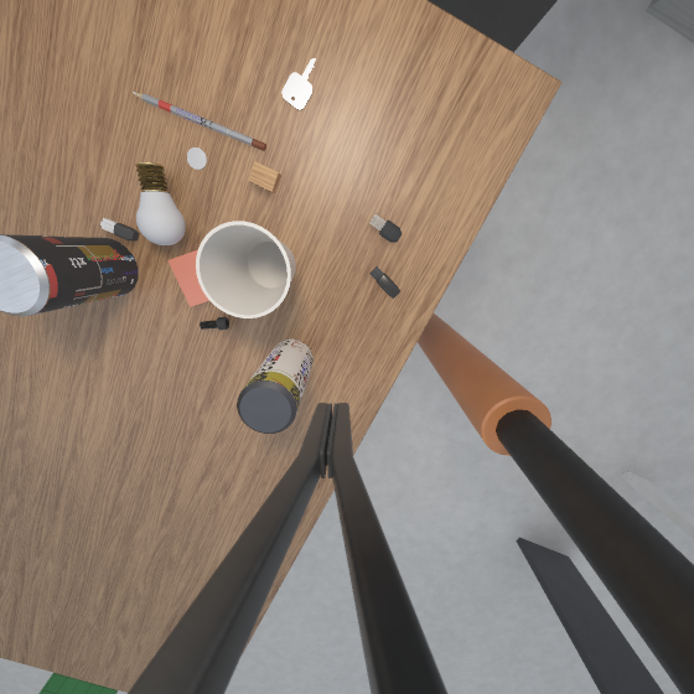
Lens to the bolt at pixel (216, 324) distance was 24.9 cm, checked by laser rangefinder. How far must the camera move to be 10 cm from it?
14.9 cm.
